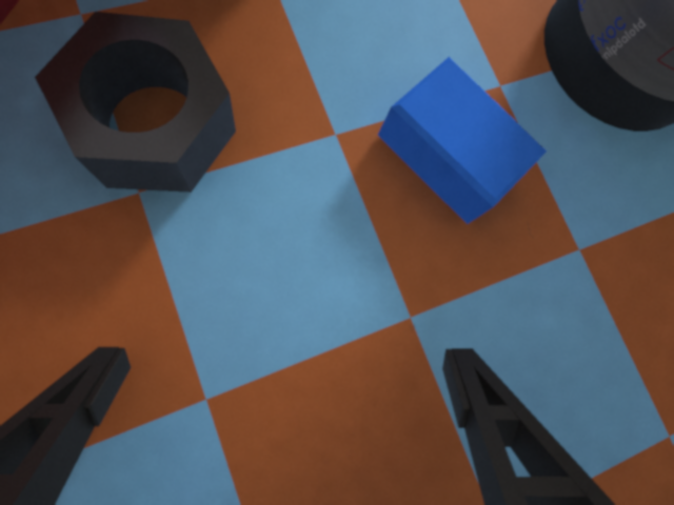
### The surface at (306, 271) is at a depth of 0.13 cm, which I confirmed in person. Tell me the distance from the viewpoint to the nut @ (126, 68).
Looks like 9.9 cm.

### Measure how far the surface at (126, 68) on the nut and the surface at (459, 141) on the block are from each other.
Around 7.5 cm.

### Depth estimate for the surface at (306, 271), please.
It looks closer to 10.3 cm, so I'd double-check that 0.13 cm.

